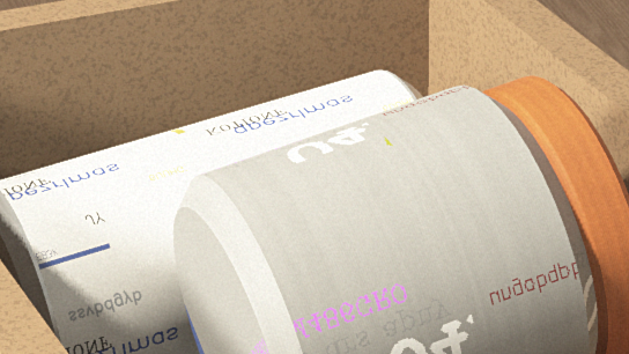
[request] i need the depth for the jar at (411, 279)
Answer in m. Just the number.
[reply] 0.665
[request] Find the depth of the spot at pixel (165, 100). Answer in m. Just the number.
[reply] 0.831
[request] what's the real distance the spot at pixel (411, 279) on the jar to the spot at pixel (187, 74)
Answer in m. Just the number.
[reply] 0.183
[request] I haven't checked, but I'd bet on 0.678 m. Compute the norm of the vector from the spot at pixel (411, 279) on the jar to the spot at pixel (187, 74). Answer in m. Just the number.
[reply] 0.183
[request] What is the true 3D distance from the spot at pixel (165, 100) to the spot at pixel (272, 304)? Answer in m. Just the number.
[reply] 0.182
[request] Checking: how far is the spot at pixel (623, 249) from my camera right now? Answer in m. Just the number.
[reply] 0.684
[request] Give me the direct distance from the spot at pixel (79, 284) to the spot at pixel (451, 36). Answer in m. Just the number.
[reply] 0.163
